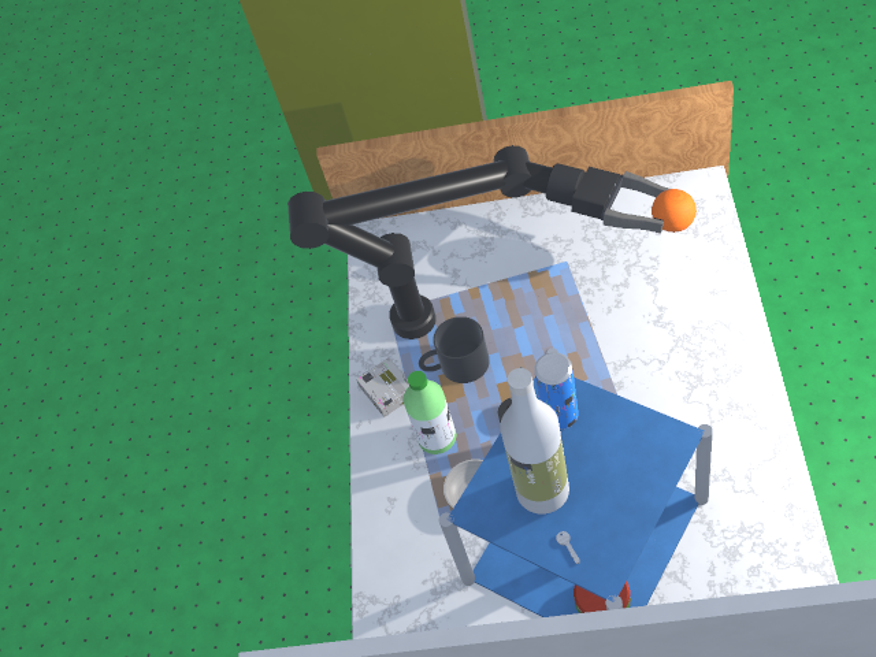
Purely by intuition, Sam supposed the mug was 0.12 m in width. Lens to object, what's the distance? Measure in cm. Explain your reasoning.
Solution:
Actual span ~ 10.5 cm
Endpoints: (433, 339), (489, 359)
Apparent span = sqrt((489 - 433)**2 + (359 - 339)**2) = 59 px
Focal length ~ 1130 px
Distance = focal length * actual span / apparent span = 1130 * 10.5 / 59 = 201.1 cm
